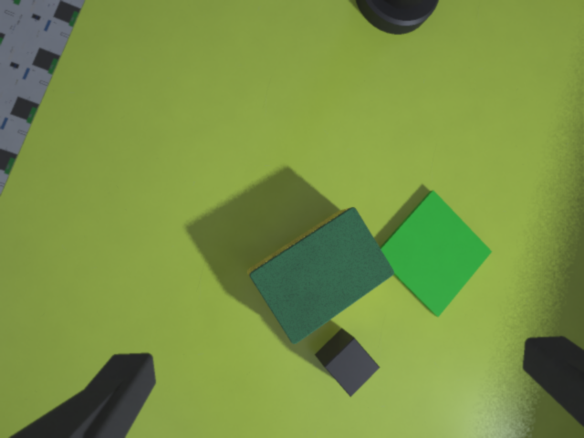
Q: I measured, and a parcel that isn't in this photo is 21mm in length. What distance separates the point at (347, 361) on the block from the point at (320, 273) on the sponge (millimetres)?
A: 83mm
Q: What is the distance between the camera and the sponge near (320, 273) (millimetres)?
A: 327mm
